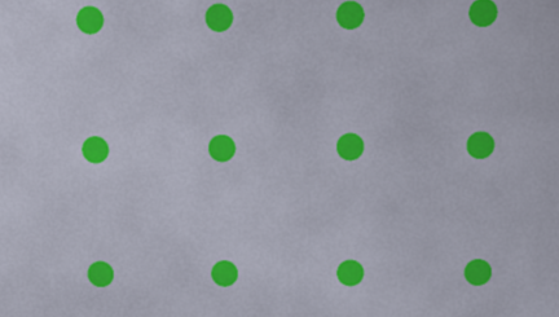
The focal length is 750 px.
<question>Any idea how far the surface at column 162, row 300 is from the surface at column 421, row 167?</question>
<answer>Roughly 0.078 m.</answer>
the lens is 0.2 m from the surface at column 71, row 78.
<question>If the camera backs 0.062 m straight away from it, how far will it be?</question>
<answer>0.262 m.</answer>
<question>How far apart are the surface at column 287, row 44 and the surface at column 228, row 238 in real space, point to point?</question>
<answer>Roughly 0.054 m.</answer>
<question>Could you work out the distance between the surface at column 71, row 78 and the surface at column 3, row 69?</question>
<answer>Roughly 0.018 m.</answer>
